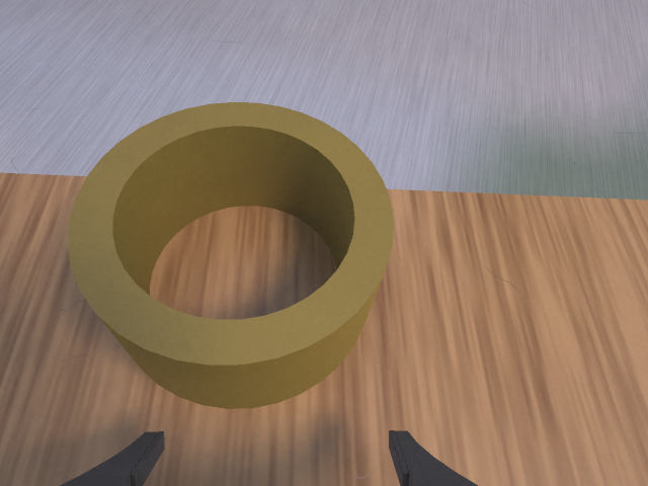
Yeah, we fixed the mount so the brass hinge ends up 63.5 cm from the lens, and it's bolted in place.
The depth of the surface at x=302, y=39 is 28.4 cm.
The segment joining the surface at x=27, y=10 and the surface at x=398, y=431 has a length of 31.3 cm.
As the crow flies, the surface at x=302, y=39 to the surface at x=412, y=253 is 16 cm.
